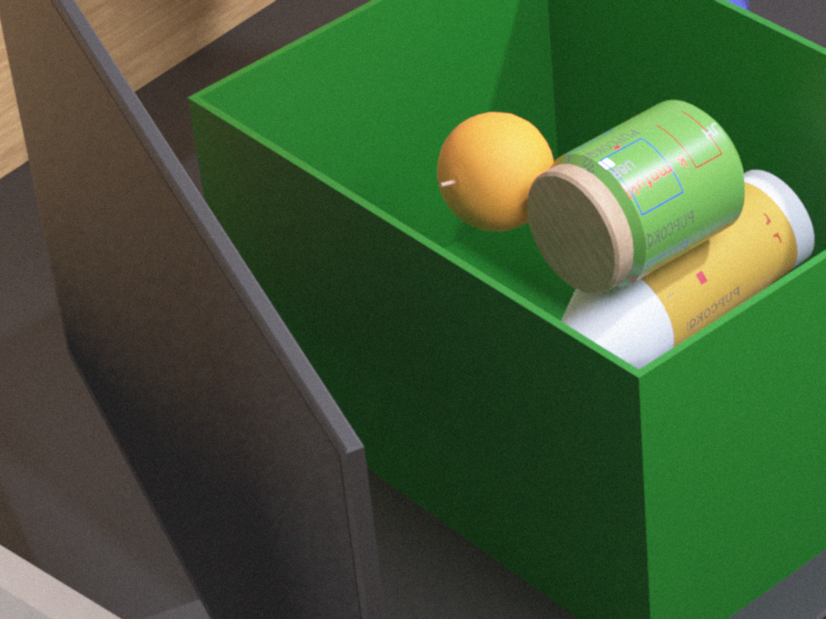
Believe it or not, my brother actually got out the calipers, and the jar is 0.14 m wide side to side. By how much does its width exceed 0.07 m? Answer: 0.07 m
